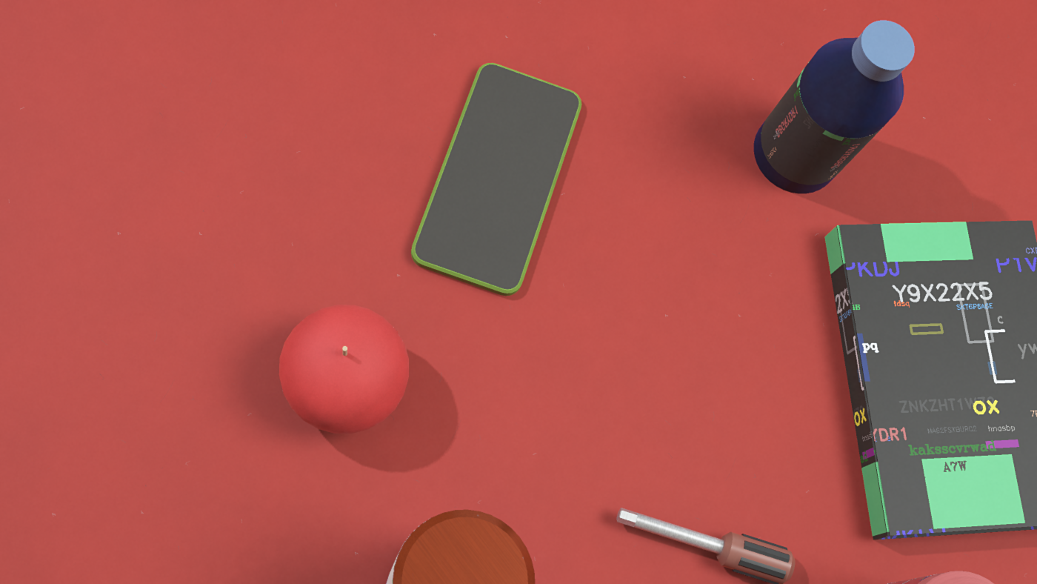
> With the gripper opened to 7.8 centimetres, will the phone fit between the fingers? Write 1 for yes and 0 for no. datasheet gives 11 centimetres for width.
0
